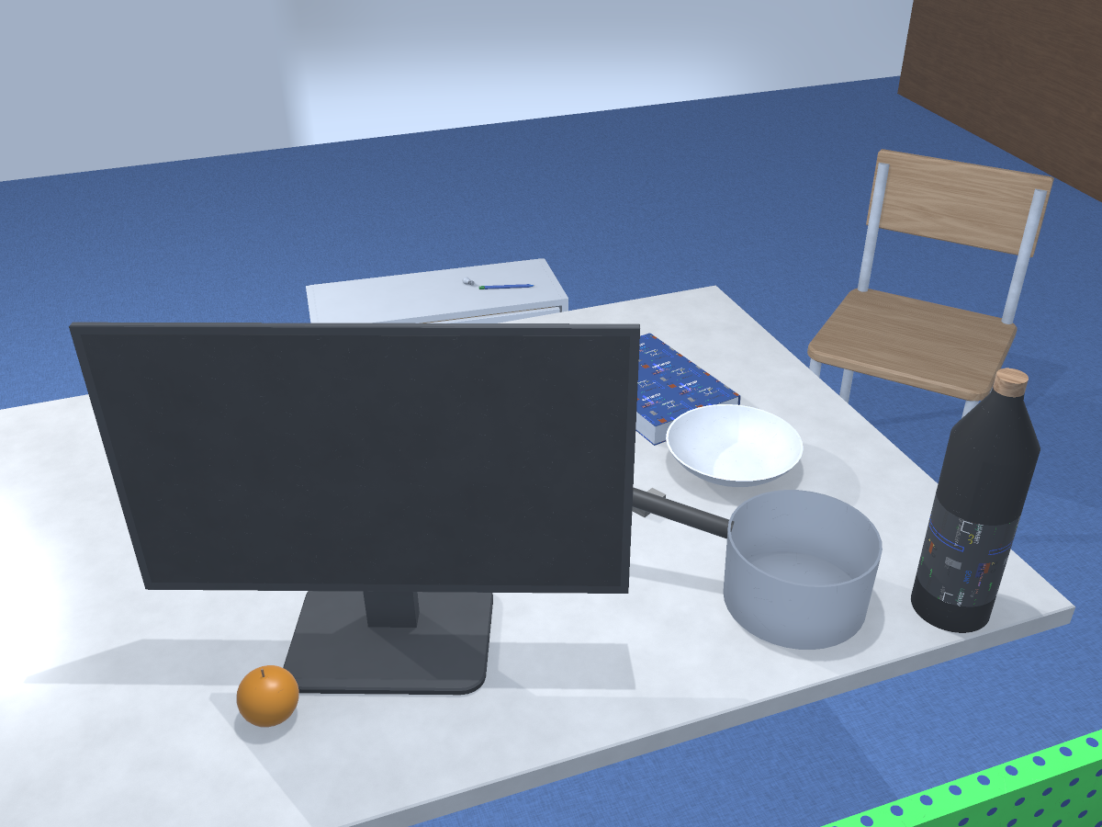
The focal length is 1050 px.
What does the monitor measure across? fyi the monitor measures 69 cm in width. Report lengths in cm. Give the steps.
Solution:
Actual size ≈ 69.0 cm (as stated)
There's nothing to calculate: the width is 69.0 cm.
